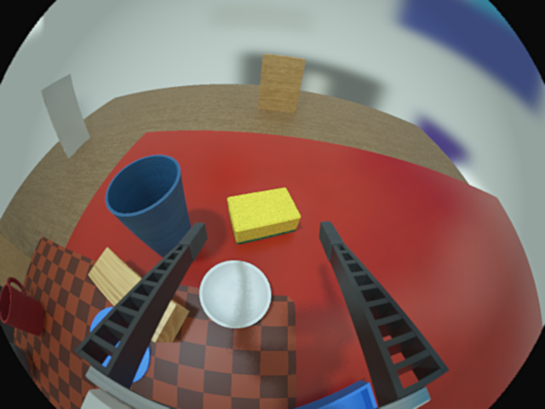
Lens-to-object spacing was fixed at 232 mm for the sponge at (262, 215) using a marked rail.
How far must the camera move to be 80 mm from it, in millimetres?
152
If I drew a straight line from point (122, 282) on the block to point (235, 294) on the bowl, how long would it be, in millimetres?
131
